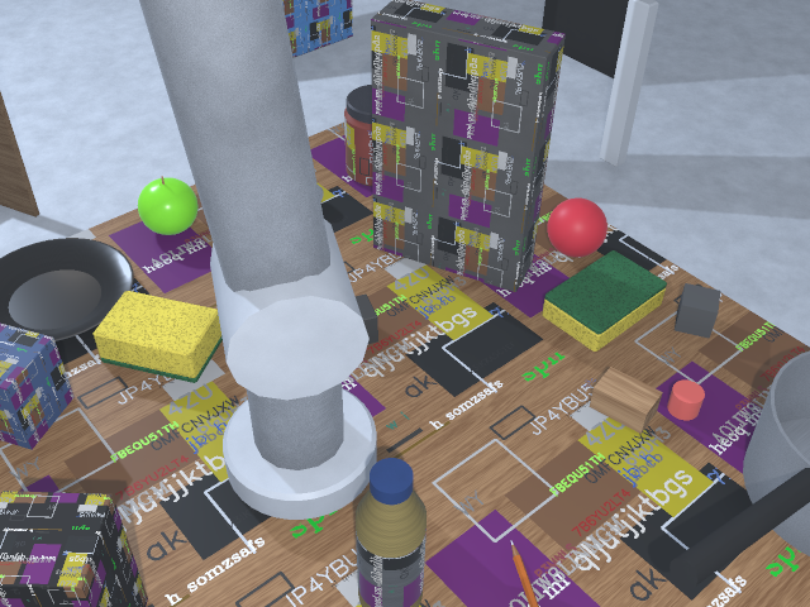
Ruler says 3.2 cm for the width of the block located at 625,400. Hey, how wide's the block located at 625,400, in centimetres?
Using the given value, 3.2 cm.

